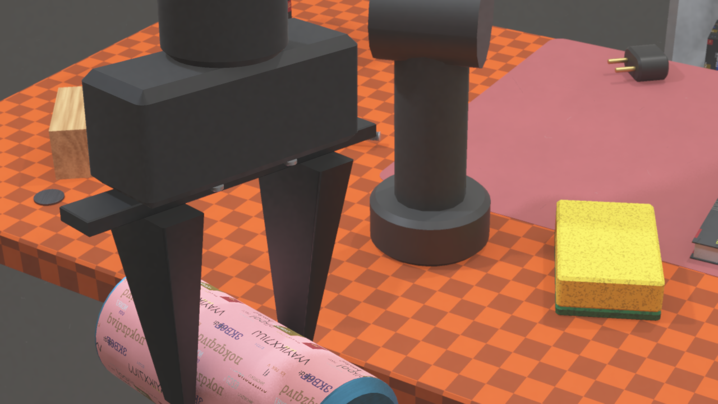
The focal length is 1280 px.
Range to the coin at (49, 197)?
94.5cm
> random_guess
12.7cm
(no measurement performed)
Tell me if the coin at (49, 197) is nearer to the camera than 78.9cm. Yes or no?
No
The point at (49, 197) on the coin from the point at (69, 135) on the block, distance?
4.9cm
